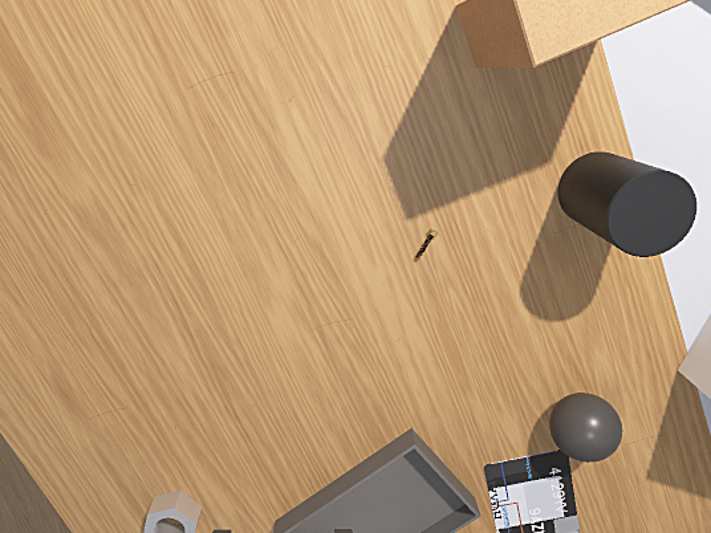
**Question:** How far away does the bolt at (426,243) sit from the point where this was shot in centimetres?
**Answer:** 33.4cm

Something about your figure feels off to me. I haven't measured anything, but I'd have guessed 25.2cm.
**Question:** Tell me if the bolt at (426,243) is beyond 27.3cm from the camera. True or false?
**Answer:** True

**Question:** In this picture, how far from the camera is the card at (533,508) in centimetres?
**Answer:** 39.9cm

